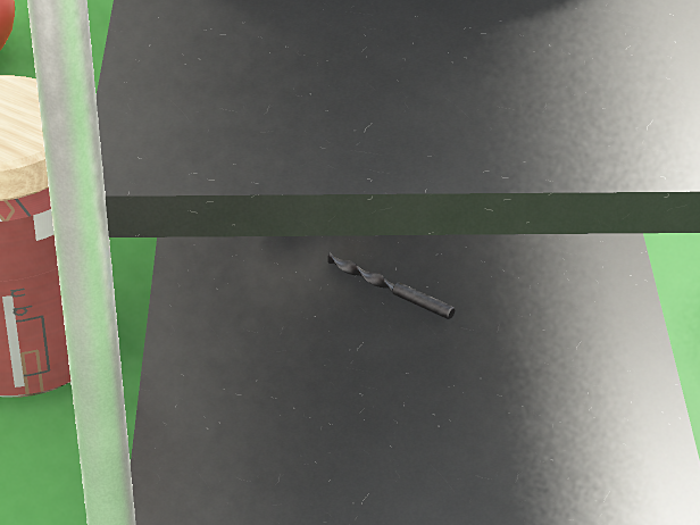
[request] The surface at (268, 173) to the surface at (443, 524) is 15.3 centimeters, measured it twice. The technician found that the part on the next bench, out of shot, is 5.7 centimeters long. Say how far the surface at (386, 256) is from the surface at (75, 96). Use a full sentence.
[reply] The straight-line distance between the surface at (386, 256) and the surface at (75, 96) is 26.4 centimeters.
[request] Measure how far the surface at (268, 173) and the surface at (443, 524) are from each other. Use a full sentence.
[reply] Measured in 3D, the distance from the surface at (268, 173) to the surface at (443, 524) is 15.3 centimeters.
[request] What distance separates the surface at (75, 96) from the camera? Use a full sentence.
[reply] The distance between the lens and the surface at (75, 96) is 46.5 centimeters.
